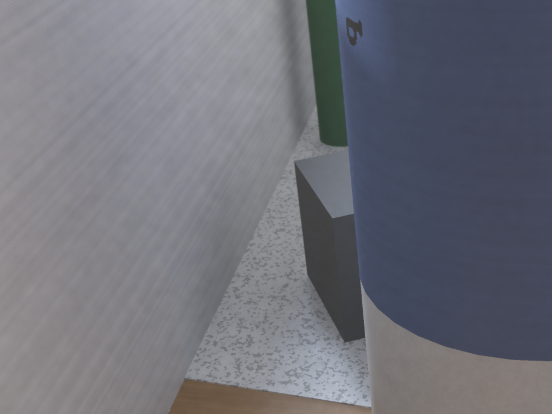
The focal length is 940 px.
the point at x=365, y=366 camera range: 209 millimeters
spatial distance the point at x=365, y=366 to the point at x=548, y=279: 82 millimeters
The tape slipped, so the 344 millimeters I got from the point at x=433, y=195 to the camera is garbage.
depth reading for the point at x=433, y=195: 134 millimeters
